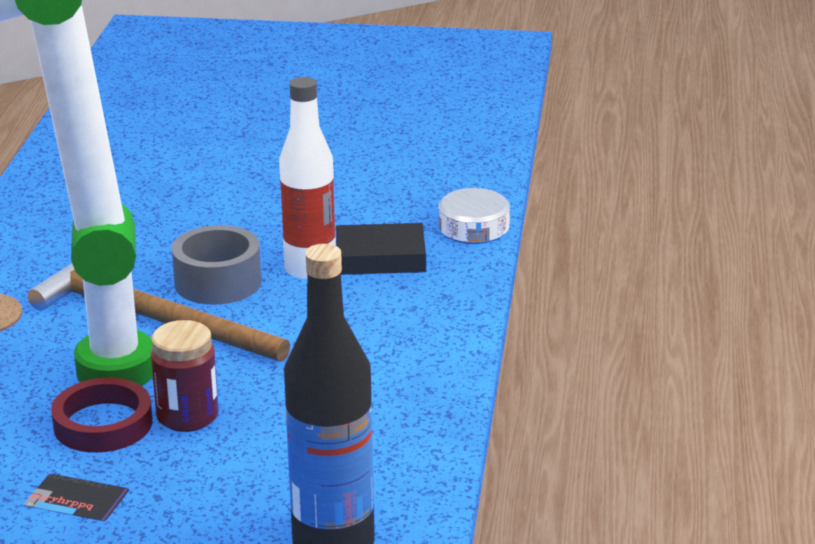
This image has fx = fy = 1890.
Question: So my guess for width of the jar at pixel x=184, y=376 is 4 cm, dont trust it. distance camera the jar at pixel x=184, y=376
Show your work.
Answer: Physical span ≈ 6.2 cm
Endpoints: (153, 378), (216, 373)
Apparent span = √((216 − 153)² + (378 − 373)²) = 63 px
Distance from the camera = focal length × physical span ÷ apparent span = 1890 × 6.2 ÷ 63 = 186.0 cm
